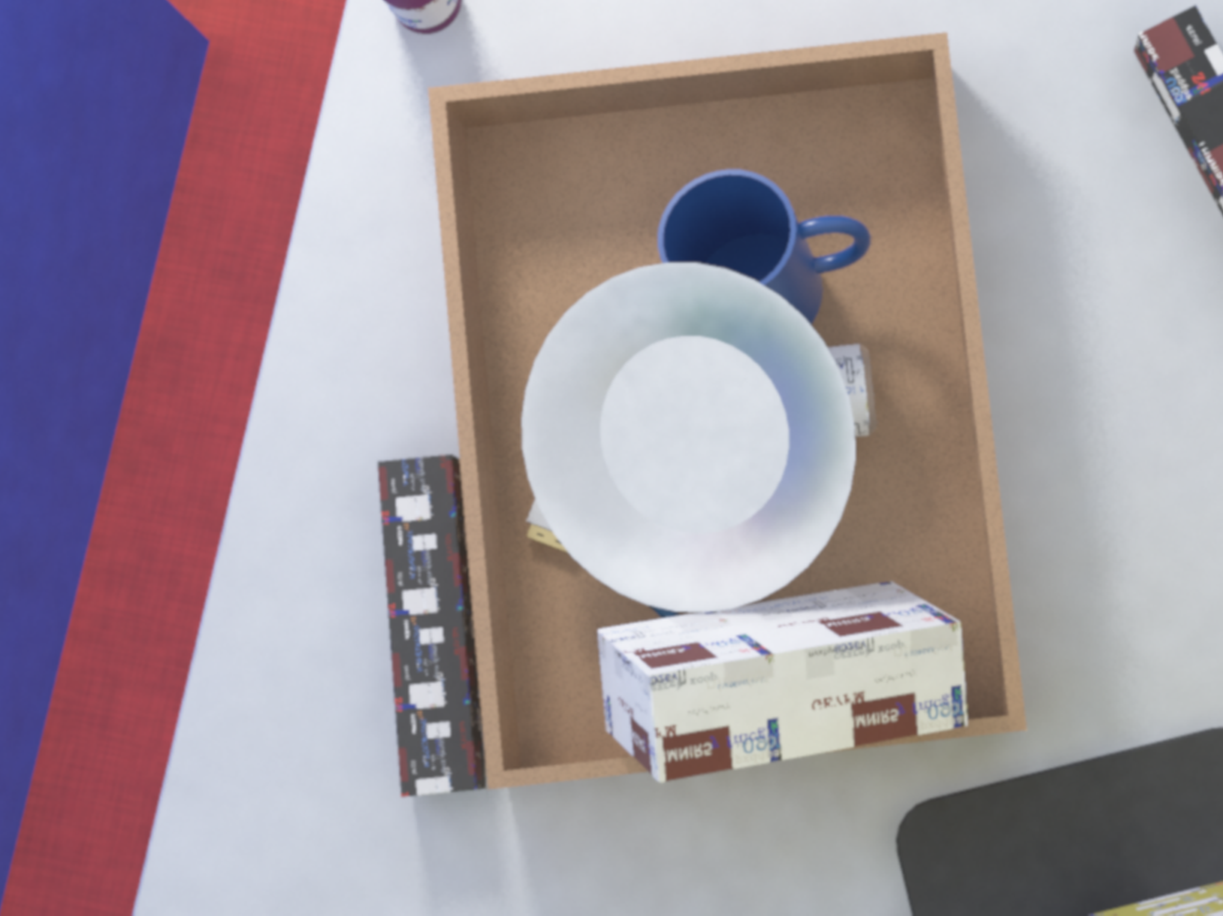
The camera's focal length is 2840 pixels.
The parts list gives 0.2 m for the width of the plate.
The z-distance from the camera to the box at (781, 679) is 1.55 m.
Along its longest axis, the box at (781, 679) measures 0.2 m.
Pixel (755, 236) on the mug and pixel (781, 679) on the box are 0.3 m apart.
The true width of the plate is 0.2 m.
